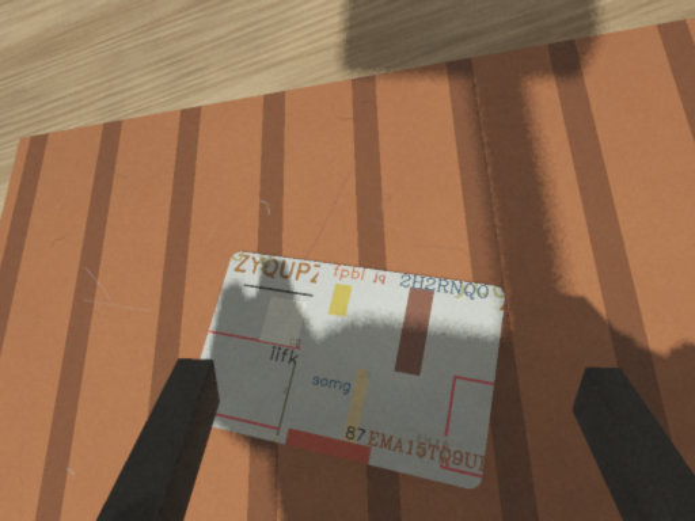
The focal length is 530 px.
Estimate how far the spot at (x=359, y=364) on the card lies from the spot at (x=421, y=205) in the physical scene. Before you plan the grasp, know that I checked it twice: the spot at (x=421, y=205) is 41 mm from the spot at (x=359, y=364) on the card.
Straight line: 41 mm.
